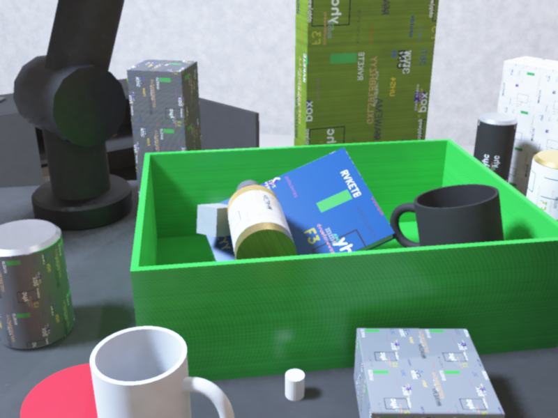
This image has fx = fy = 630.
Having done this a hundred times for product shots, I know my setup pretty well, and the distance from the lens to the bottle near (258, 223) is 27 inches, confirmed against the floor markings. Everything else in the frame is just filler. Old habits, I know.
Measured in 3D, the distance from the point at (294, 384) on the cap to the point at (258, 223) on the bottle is 7 inches.
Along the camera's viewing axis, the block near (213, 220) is 31 inches out.
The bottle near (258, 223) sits 27 inches from the camera.
